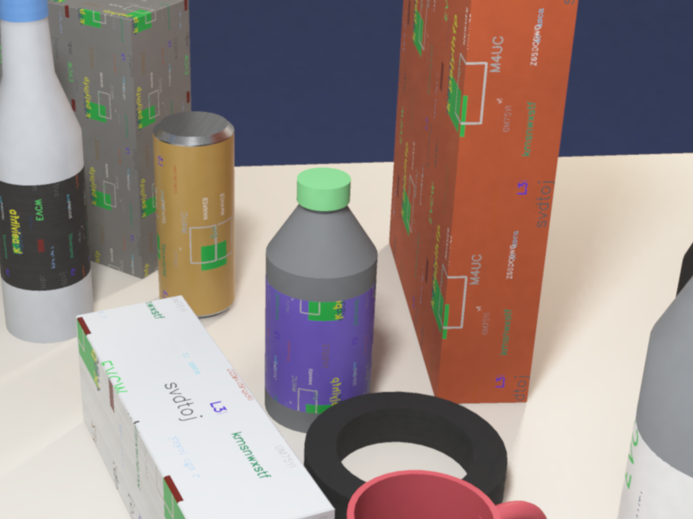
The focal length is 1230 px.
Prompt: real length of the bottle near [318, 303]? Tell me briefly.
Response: Somewhere around 144 mm.

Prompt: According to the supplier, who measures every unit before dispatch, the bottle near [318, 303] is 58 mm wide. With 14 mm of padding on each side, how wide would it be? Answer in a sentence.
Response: That would be 86 mm.

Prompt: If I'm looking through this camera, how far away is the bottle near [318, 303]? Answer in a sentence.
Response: The depth is 638 mm.

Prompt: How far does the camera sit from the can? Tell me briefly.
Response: 747 mm.

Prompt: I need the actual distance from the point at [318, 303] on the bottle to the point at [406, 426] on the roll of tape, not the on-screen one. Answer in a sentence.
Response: I get 87 mm.

